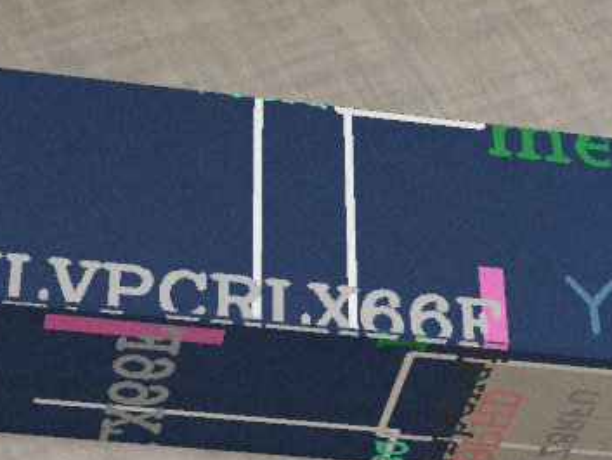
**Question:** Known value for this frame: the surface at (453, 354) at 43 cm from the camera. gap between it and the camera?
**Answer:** 43 cm

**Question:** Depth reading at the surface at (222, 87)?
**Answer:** 52.8 cm

